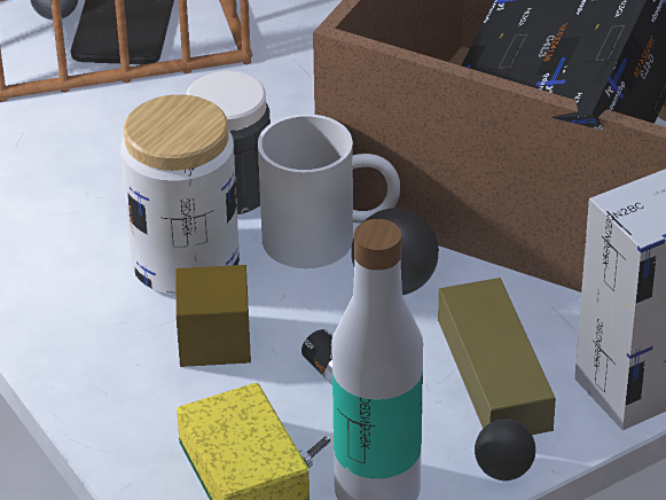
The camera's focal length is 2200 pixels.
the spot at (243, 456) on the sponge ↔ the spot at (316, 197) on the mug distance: 0.24m.
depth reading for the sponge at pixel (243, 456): 1.51m.
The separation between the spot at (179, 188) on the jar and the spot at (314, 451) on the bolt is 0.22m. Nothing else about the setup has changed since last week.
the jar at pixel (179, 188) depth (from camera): 1.62m.
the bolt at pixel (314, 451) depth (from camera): 1.55m.
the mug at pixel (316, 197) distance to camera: 1.67m.
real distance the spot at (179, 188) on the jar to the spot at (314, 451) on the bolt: 0.22m.
